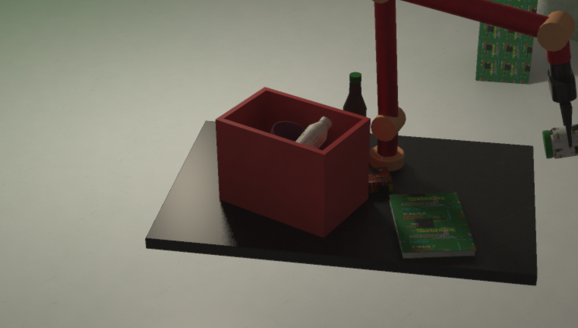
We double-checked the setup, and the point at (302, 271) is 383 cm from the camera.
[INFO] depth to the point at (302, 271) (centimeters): 383
